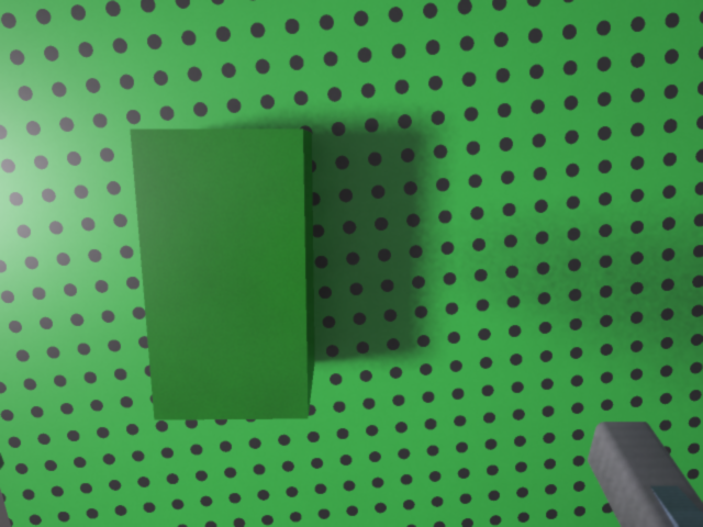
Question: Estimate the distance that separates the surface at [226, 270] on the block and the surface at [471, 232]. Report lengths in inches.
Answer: approx. 4 inches

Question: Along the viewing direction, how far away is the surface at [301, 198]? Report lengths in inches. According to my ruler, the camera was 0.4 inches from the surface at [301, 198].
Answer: Roughly 6.6 inches. The 0.4 inches figure must have the wrong number or unit.

